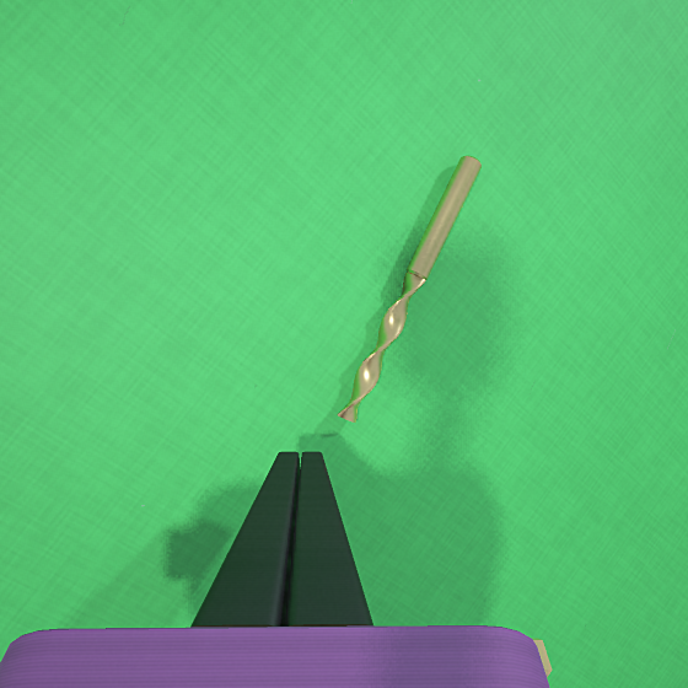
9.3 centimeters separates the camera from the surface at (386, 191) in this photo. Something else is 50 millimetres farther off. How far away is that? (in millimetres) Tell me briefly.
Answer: That comes to 143 millimetres.
